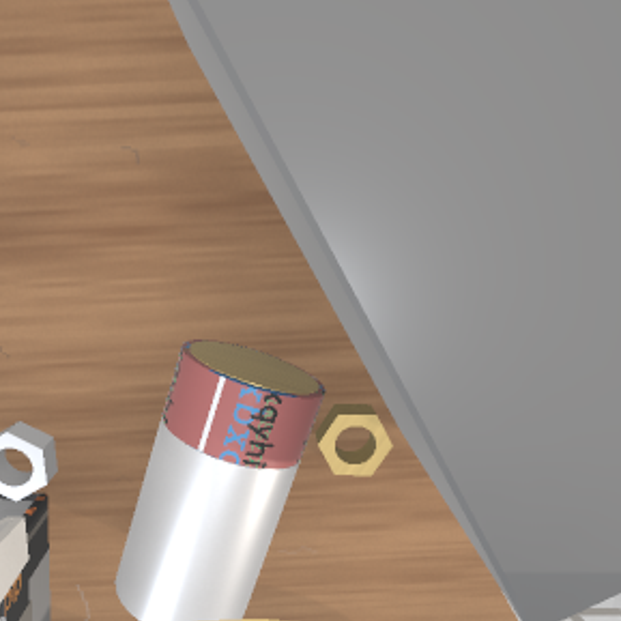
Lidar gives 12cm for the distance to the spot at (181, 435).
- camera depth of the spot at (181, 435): 12cm.
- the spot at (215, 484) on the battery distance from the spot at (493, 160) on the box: 8cm.
